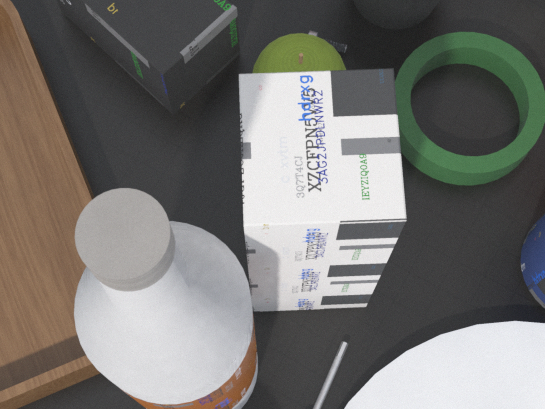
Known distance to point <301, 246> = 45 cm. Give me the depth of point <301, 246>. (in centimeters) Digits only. 45
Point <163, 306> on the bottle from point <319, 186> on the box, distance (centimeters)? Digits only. 10.5
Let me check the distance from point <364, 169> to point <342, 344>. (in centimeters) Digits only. 19.1
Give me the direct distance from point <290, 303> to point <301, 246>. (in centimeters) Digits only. 13.1
